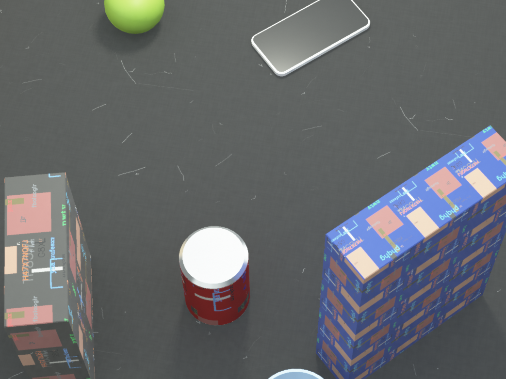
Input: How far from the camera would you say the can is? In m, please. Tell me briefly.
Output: Roughly 1.303 metres from the viewpoint.
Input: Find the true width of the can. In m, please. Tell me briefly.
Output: Maybe 0.072 metres.
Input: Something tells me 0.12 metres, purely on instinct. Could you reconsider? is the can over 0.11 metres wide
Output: no
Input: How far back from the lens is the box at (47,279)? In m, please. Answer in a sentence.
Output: That's 1.199 metres.
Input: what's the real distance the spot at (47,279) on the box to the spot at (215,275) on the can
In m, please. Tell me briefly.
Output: Estimated: 0.188 metres.
